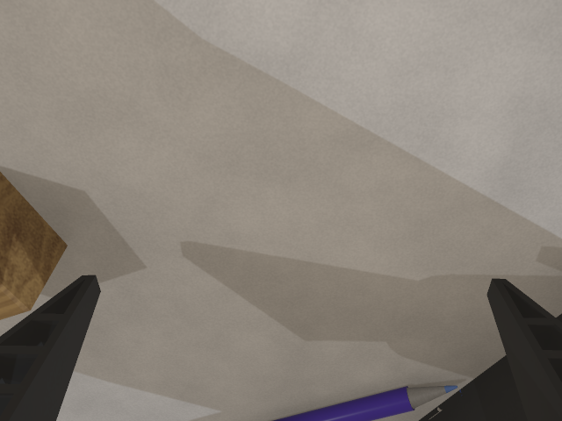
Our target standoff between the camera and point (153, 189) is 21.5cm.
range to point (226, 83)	12.6cm
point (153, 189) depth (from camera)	14.7cm
